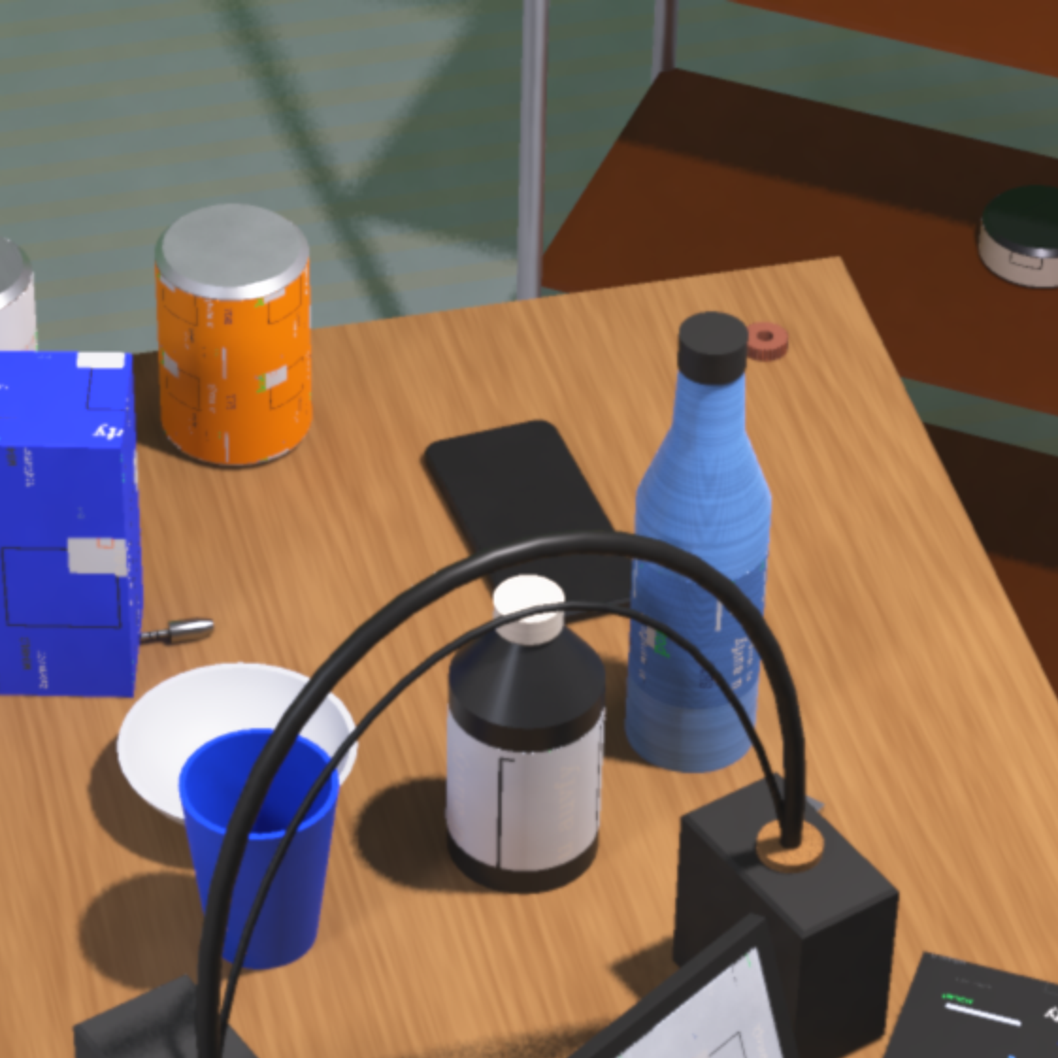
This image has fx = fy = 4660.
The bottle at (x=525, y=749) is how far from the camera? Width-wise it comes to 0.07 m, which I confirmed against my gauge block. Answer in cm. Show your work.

True size = 7.0 cm (your figure)
Edge pixels: (447, 752), (602, 752)
Apparent size = 602 - 447 = 155 px
Distance = focal length * true size / apparent size = 4660 * 7.0 / 155 = 210.5 cm
